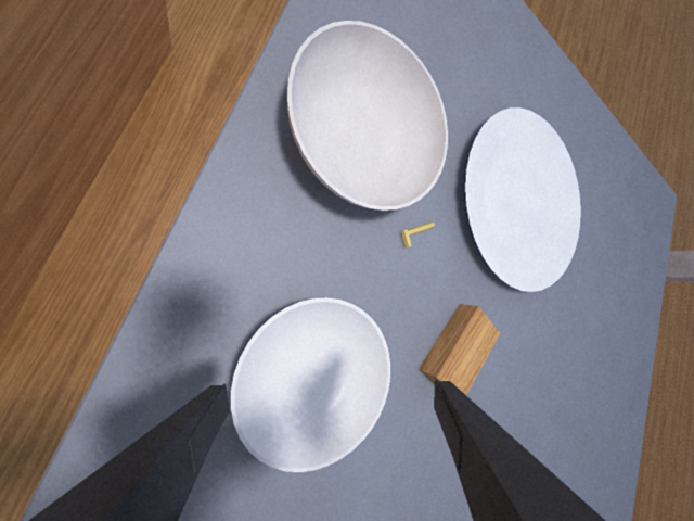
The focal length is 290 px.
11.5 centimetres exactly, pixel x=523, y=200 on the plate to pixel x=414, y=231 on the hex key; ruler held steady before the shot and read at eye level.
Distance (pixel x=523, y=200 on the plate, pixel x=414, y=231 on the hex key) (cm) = 11.5
